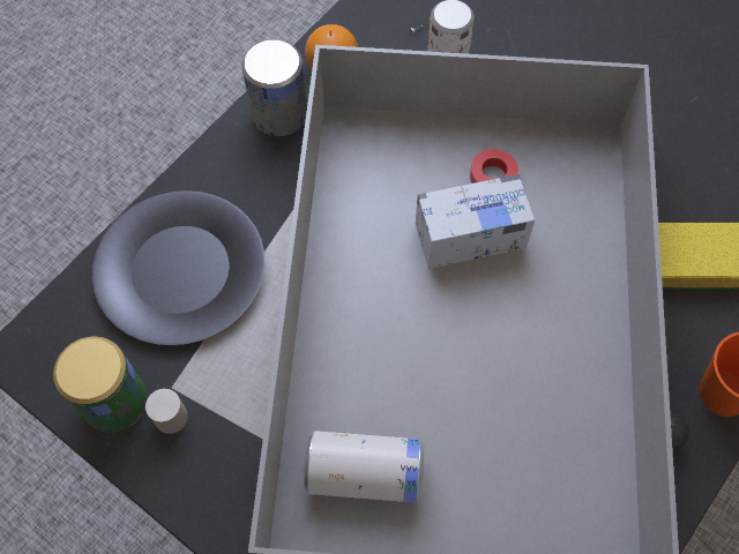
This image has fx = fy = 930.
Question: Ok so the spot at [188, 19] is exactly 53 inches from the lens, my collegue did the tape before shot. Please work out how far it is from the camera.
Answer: It's 53 inches away.

